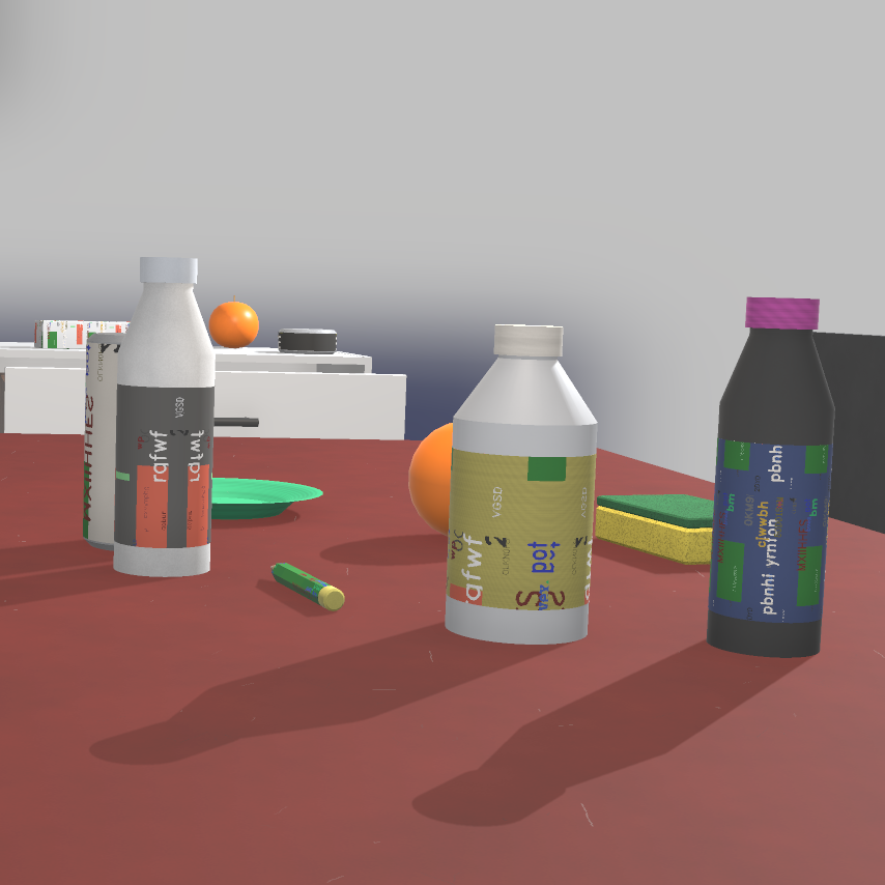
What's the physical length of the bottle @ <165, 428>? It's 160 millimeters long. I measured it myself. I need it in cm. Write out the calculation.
Physical size: about 16.0 cm (your figure)
There's nothing to calculate: the length is 16.0 cm.
